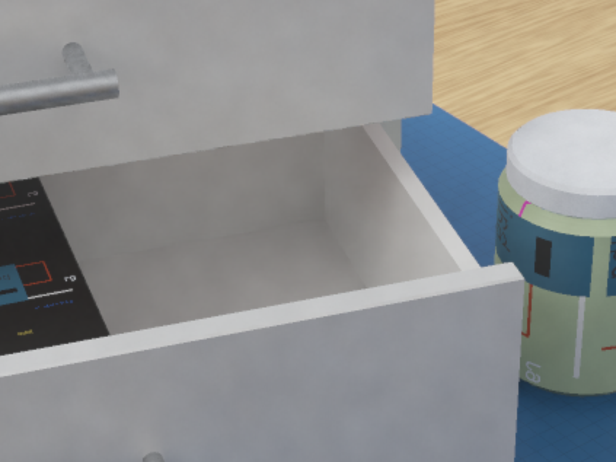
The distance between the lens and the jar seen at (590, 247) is 32.1 inches.
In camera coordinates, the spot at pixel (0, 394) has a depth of 27.2 inches.
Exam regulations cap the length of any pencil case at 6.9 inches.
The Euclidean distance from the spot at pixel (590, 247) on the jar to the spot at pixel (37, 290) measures 9 inches.
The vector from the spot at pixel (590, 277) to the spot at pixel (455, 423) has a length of 4.1 inches.
